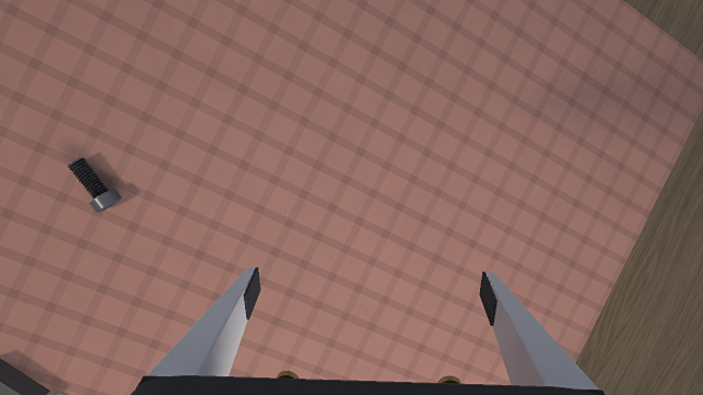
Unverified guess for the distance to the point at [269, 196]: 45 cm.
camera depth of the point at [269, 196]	44 cm
